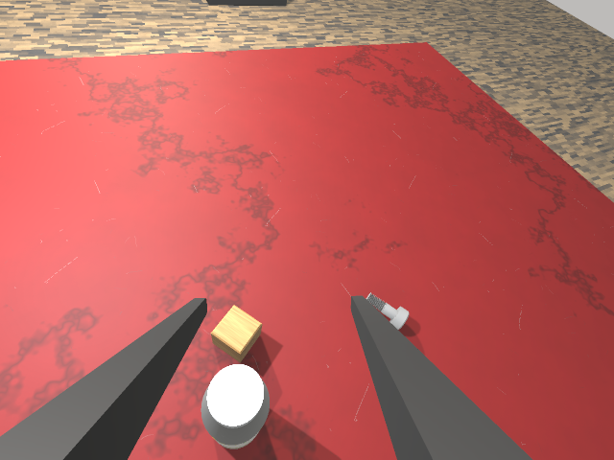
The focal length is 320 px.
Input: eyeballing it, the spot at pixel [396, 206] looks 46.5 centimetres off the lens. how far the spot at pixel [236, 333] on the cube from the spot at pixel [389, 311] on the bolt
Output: 16 centimetres
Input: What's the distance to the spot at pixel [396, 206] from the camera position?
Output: 45.7 centimetres
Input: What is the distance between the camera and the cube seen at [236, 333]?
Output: 28.6 centimetres
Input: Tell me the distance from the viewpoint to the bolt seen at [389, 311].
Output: 34.2 centimetres
